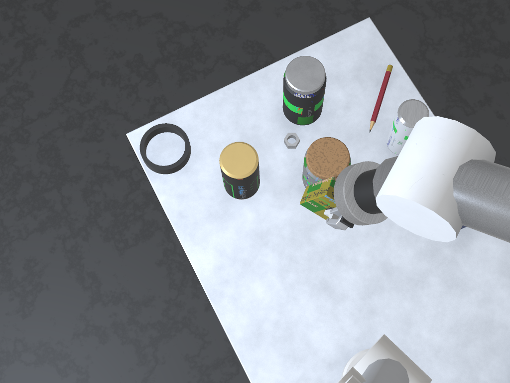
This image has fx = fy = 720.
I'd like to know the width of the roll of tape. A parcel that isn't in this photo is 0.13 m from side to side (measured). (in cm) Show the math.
Depth ≈ 132.3 cm
Opposite edges: (142, 156), (188, 140)
Apparent size = sqrt((188 - 142)^2 + (156 - 140)^2) = 49 px
Real size = depth * apparent size / focal length = 132.3 * 49 / 720 = 9.0 cm
